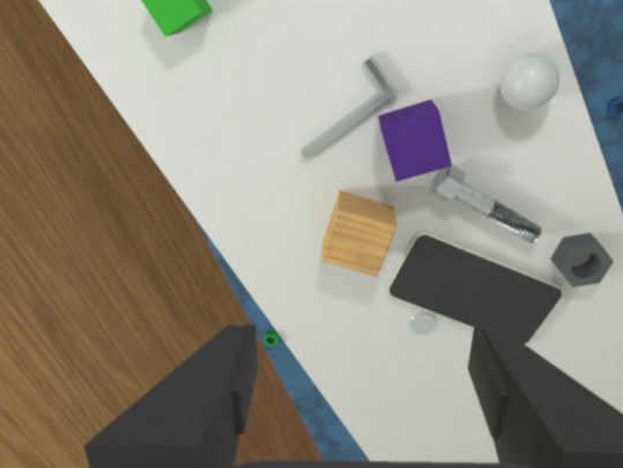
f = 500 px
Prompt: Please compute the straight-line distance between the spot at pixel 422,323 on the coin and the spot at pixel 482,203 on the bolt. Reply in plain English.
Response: Close to 14 cm.

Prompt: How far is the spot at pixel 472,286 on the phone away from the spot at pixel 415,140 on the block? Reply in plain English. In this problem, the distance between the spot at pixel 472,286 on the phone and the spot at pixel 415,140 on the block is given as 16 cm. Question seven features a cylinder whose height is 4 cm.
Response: 16 cm, as you mentioned.

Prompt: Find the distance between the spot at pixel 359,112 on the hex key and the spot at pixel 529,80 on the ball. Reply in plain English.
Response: Straight line: 12 cm.

